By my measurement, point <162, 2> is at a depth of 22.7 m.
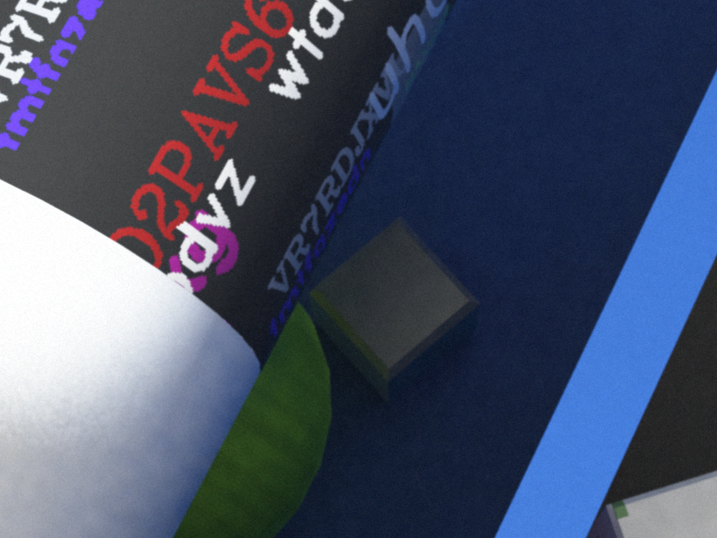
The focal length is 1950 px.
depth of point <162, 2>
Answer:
It looks closer to 22.7 cm, so I'd double-check that 22.7 m.
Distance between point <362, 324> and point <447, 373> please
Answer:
2.5 cm
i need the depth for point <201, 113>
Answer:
22.6 cm
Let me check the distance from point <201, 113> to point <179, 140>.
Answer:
0.4 cm
